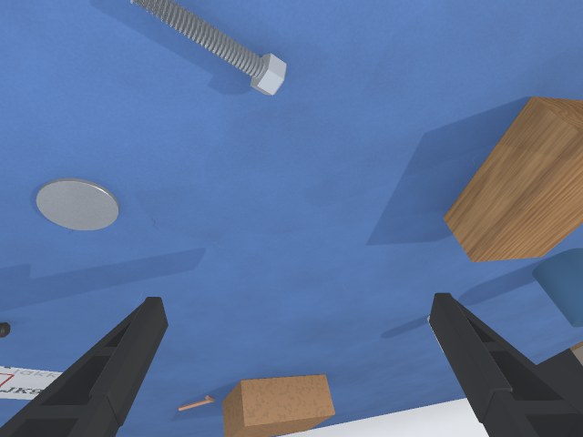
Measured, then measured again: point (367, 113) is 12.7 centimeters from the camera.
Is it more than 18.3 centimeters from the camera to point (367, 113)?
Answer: no
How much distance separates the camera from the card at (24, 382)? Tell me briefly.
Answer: The depth of the card at (24, 382) is 24.3 centimeters.
